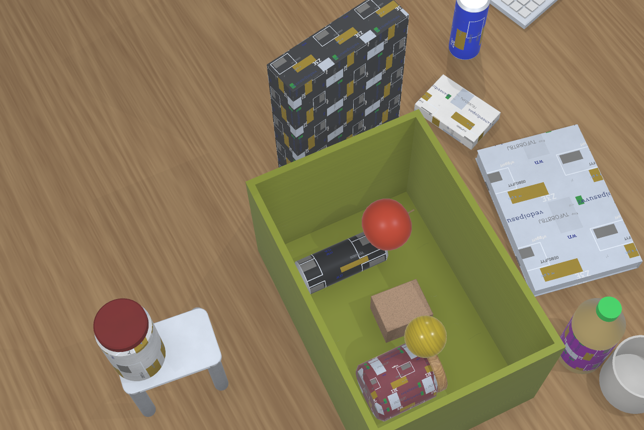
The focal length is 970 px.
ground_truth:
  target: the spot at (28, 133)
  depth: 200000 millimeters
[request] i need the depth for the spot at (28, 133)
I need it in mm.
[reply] About 1584 millimeters, going by the photo. Is 200000 millimeters a typo?
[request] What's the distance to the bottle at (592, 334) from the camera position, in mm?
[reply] About 1273 millimeters.
